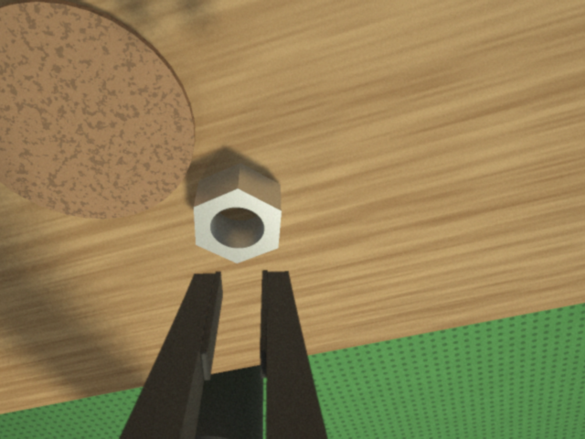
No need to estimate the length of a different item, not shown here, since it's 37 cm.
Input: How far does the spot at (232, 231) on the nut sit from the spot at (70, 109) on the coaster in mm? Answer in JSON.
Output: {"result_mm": 89}
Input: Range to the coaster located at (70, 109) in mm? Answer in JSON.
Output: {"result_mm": 195}
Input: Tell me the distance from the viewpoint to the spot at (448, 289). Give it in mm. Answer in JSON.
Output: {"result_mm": 280}
